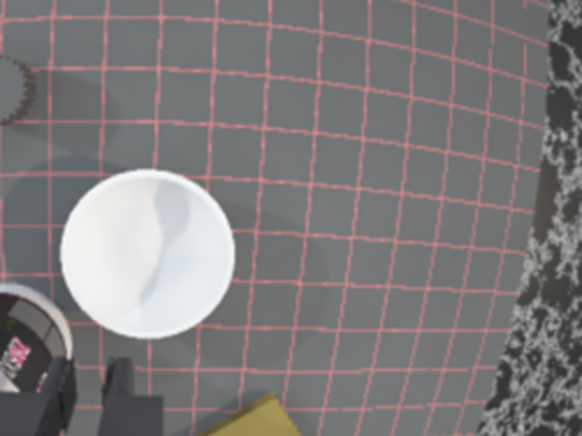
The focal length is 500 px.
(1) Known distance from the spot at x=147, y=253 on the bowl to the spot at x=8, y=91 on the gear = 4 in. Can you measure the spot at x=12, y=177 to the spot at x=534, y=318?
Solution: 59 in
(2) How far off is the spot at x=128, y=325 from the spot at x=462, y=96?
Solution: 8 in
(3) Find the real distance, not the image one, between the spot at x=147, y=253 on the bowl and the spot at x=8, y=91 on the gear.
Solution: 4 in
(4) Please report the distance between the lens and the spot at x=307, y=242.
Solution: 10 in
